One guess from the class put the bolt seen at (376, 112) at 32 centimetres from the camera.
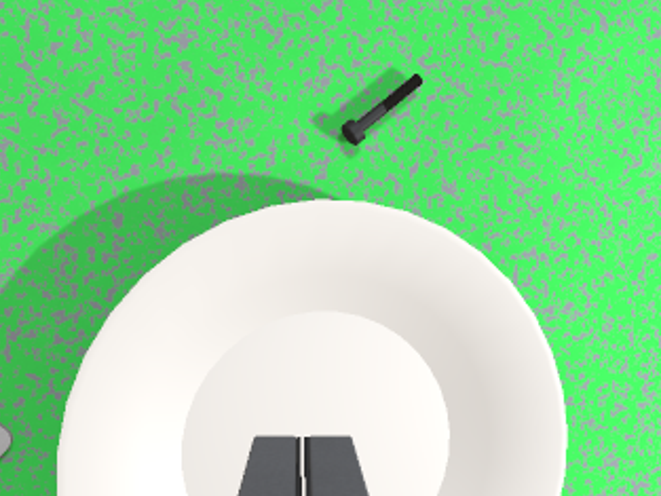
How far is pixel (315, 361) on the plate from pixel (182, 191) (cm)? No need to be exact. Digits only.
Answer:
8
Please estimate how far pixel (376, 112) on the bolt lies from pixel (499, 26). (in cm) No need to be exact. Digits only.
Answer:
7
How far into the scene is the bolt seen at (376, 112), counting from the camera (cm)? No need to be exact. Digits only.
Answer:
24
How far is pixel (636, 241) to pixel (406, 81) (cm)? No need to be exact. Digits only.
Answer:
13
